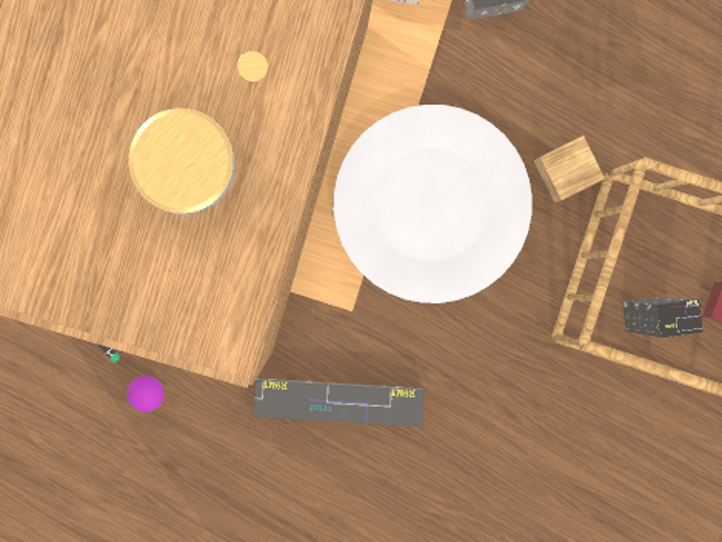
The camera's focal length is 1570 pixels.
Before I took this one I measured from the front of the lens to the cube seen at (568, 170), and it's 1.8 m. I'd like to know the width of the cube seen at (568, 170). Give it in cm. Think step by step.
Distance from the camera ≈ 180.0 cm (as stated)
Edges: (546, 181), (594, 157)
Span in the image = sqrt((594 - 546)^2 + (181 - 157)^2) = 54 px
Physical span = distance from the camera * span in the image / focal length = 180.0 * 54 / 1570 = 6.2 cm
